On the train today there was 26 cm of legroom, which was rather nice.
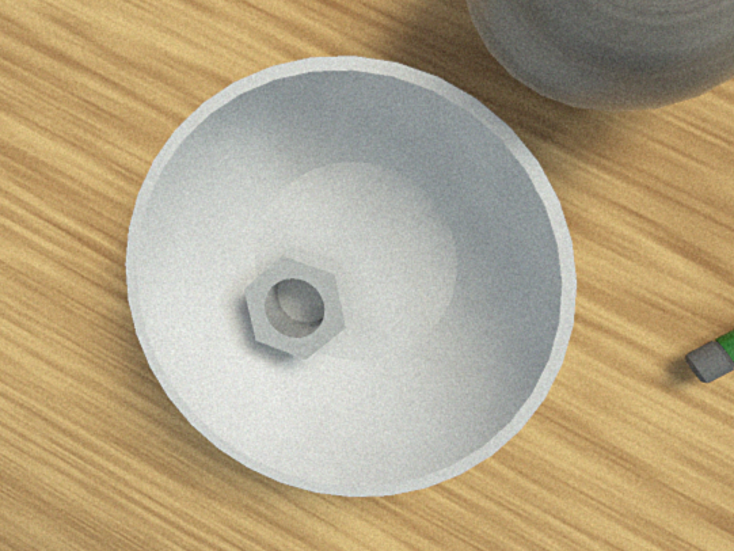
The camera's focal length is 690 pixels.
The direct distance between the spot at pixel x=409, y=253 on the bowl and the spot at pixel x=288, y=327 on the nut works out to 3.9 cm.
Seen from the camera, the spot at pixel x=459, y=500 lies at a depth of 21.3 cm.
